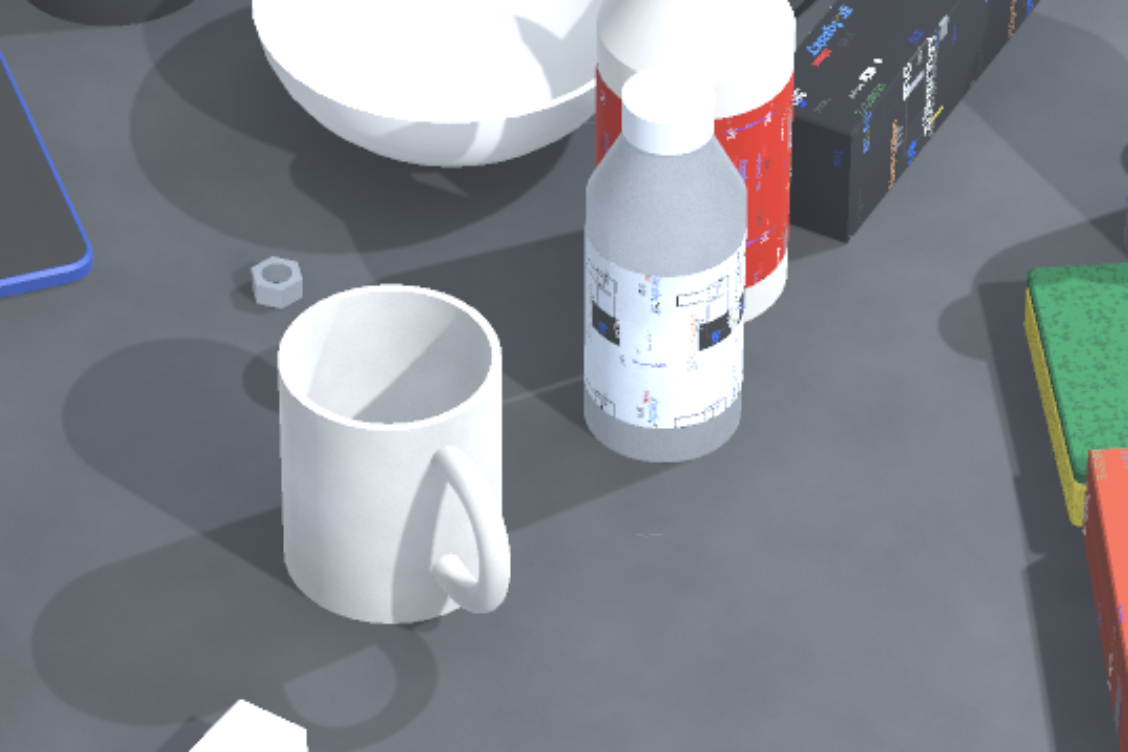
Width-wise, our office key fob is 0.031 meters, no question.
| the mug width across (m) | 0.07 |
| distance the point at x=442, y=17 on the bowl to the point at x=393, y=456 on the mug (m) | 0.32 |
